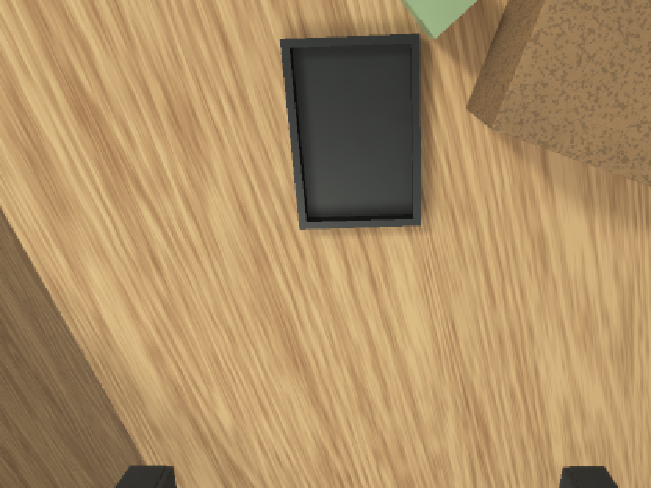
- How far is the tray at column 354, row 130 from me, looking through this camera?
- About 14.2 inches.
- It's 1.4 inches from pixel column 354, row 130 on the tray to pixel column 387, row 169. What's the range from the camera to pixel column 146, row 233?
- About 15.7 inches.
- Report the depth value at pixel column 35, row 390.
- About 64.7 inches.
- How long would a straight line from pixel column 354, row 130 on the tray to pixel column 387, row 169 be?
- 1.4 inches.
